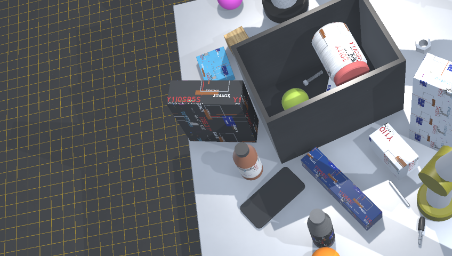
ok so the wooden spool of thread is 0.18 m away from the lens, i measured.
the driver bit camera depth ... 1.45 m
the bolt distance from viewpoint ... 1.6 m
